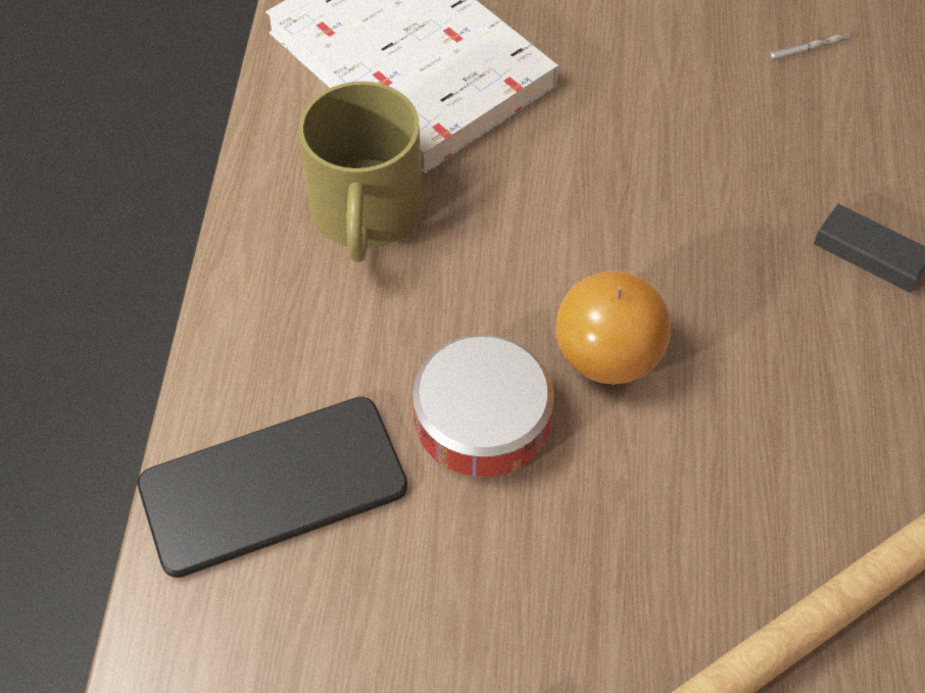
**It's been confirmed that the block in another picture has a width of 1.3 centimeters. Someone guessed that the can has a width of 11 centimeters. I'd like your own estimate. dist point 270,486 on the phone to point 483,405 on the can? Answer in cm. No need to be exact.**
14 centimeters.

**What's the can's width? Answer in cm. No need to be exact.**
8 centimeters.

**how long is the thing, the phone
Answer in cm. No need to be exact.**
15 centimeters.

